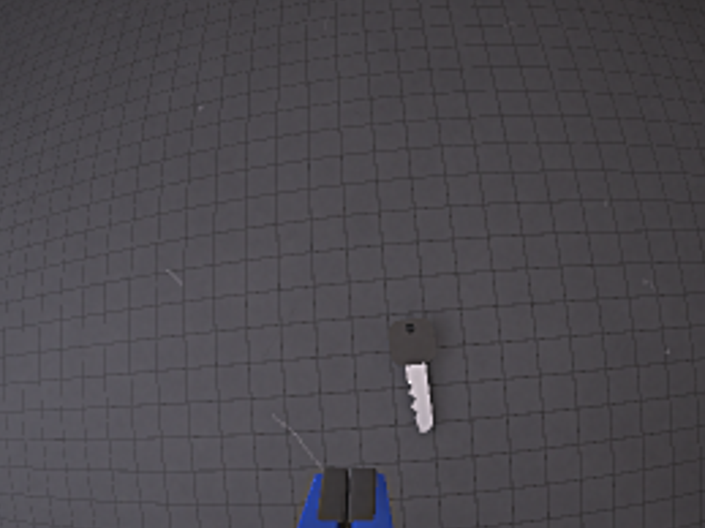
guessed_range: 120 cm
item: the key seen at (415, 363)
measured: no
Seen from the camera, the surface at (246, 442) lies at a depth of 20 cm.
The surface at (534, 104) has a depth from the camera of 22 cm.
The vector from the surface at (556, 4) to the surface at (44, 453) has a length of 38 cm.
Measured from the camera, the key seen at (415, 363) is 20 cm away.
